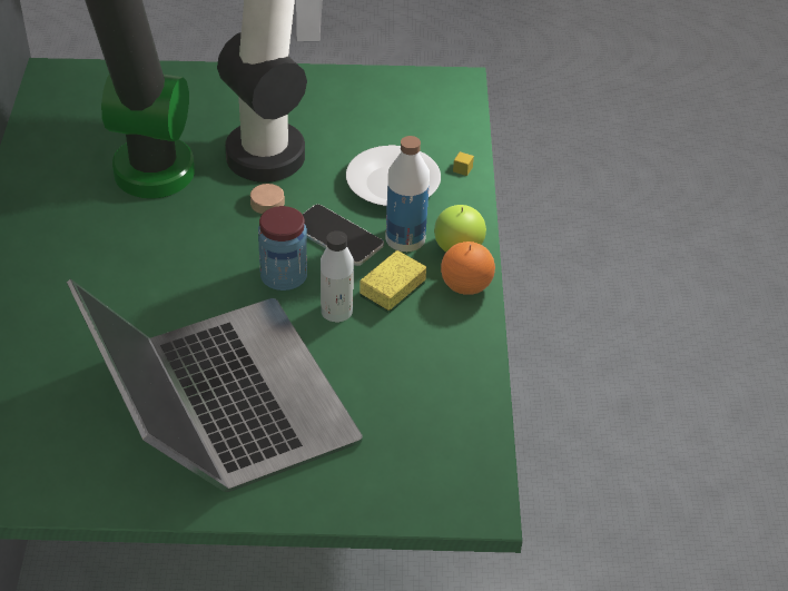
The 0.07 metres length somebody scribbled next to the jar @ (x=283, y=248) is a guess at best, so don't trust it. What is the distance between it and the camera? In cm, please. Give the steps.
Physical size ≈ 13.0 cm
Endpoints: (282, 206), (282, 289)
Size in the image = 289 - 206 = 83 px
Focal length ≈ 1330 px
Depth = focal length * physical size / size in the image = 1330 * 13.0 / 83 = 208.3 cm
